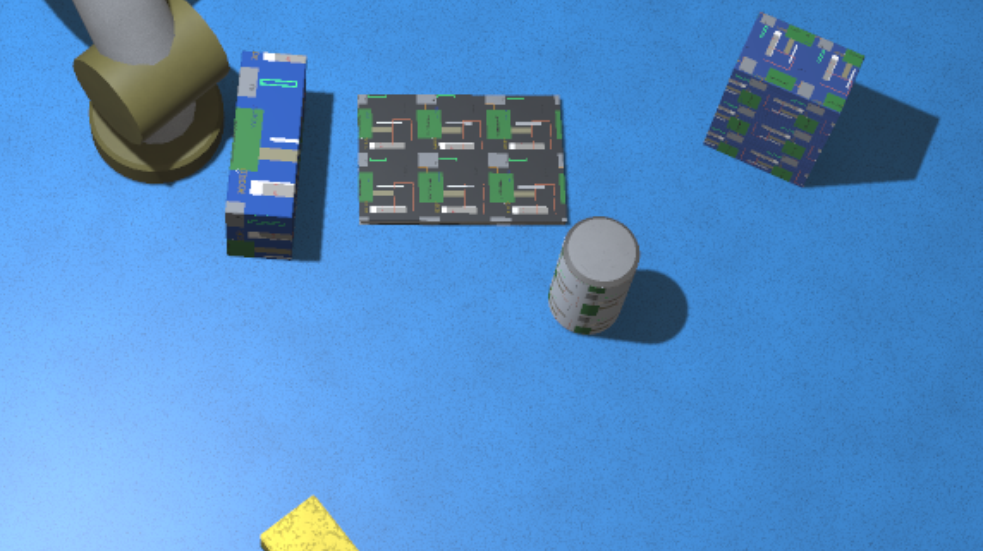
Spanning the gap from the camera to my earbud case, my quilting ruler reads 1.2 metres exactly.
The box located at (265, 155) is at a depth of 1.9 metres.
